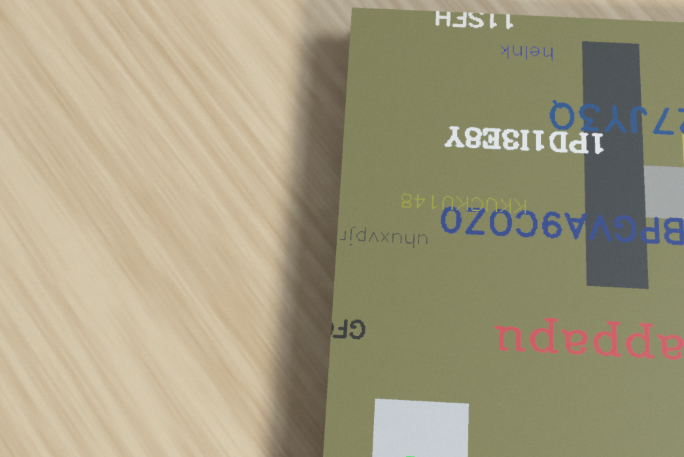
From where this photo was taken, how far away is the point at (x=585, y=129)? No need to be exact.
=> I'd say 29 centimetres.
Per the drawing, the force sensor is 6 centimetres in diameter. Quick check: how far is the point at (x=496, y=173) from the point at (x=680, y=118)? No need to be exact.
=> Estimated: 5 centimetres.
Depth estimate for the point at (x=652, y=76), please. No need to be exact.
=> About 30 centimetres.
